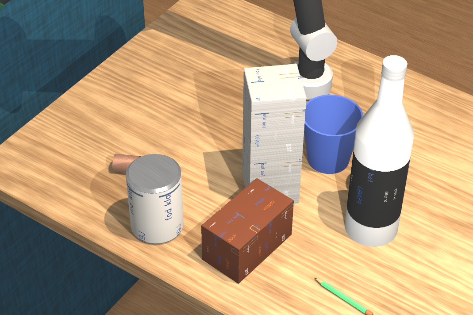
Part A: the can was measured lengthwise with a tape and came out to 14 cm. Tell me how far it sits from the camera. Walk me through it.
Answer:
True size ≈ 14.0 cm, as given
Opposite edges: (152, 154), (156, 243)
Size in pixels = √((156 − 152)² + (243 − 154)²) = 89 px
Focal length ≈ 1040 px
Distance = focal length × true size ÷ size in pixels = 1040 × 14.0 ÷ 89 = 163.6 cm
